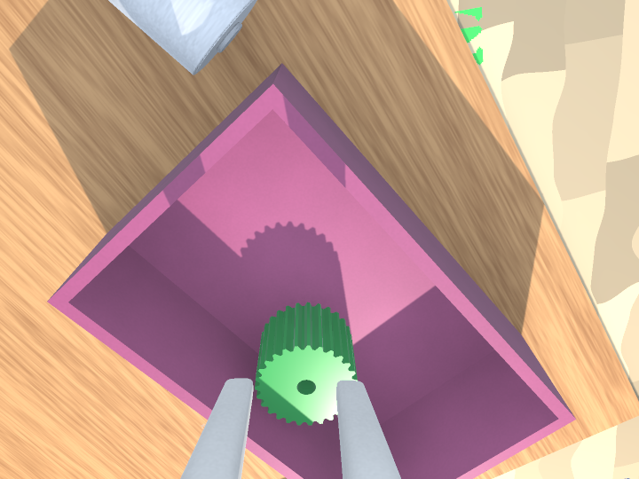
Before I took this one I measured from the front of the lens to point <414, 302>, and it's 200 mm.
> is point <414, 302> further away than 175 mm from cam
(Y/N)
Y
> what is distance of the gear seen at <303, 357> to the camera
The camera is 176 mm from the gear seen at <303, 357>.
